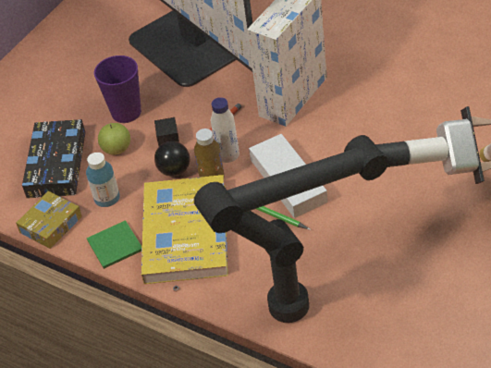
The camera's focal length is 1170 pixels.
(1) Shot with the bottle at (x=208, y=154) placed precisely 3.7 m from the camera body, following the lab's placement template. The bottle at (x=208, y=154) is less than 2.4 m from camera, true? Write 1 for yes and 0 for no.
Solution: 0
